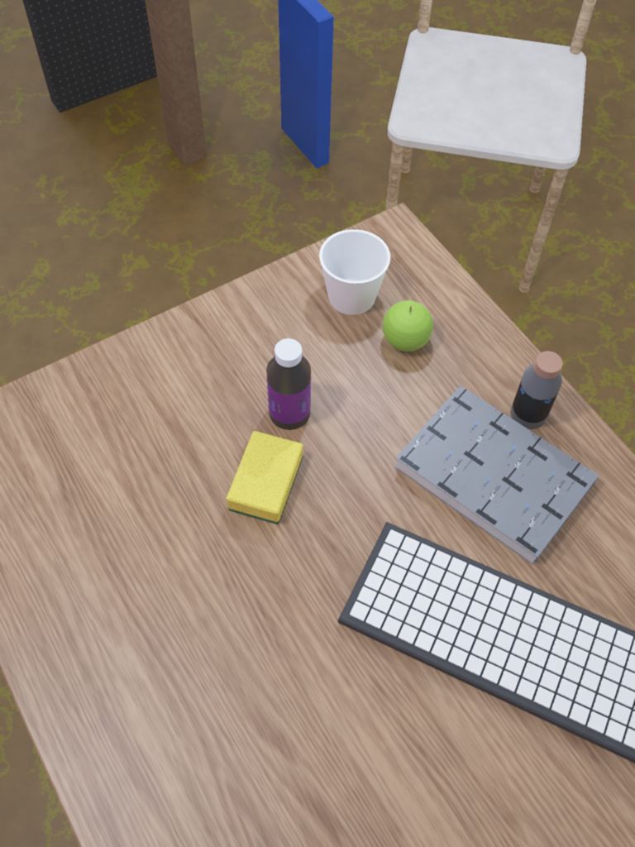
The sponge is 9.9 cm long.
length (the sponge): 9.9 cm
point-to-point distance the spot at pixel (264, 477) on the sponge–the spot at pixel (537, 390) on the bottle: 33.1 cm
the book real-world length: 19.7 cm
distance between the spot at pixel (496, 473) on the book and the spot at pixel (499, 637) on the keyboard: 19.5 cm
